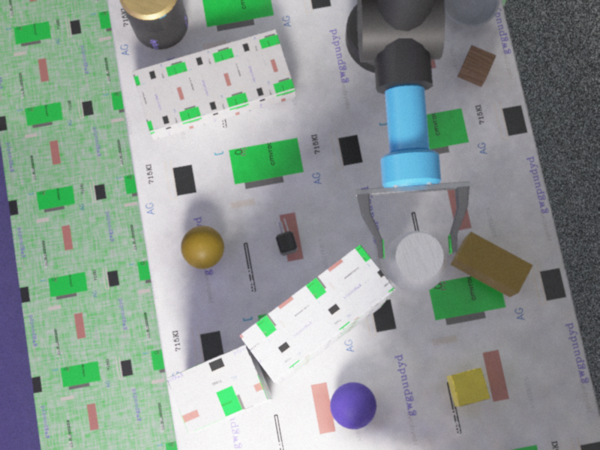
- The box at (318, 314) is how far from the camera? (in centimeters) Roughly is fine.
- 99 centimetres
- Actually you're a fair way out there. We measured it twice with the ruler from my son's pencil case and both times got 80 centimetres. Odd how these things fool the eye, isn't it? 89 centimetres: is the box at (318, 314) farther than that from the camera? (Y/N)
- N
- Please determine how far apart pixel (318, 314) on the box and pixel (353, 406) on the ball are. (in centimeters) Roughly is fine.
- 15 centimetres
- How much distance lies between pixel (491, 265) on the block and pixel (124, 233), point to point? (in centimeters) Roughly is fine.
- 76 centimetres
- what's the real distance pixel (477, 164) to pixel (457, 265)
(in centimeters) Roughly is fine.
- 11 centimetres
